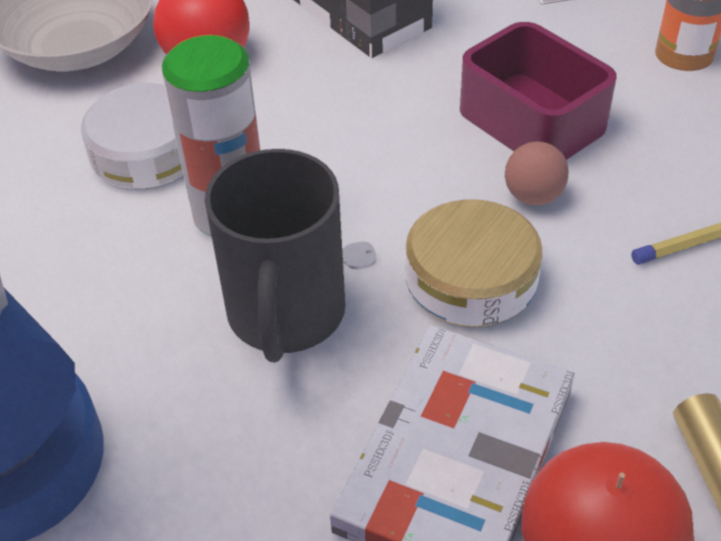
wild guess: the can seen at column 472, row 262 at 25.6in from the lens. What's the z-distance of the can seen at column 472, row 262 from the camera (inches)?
25.3
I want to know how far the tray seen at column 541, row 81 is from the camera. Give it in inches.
31.6
